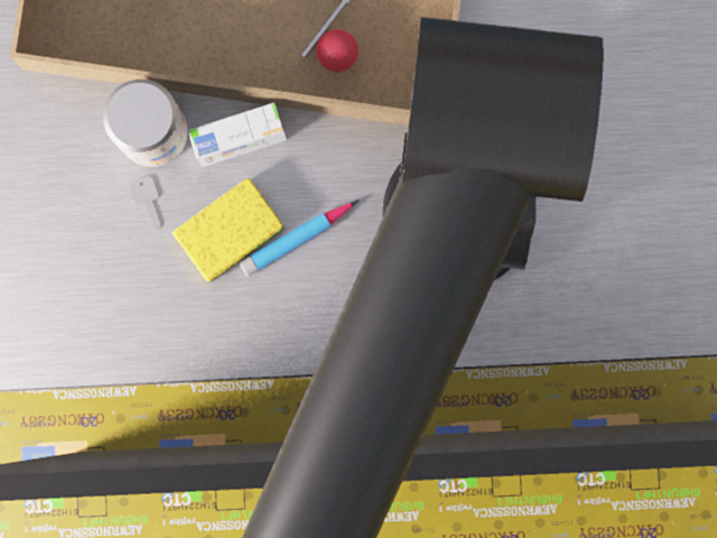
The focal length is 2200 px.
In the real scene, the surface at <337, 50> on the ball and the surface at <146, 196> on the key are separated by 0.7 feet, point to point.
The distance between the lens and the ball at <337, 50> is 6.7 feet.
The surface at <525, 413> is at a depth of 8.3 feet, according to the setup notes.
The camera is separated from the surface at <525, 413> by 8.3 feet.
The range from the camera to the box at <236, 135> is 6.2 feet.
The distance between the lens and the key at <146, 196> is 6.4 feet.
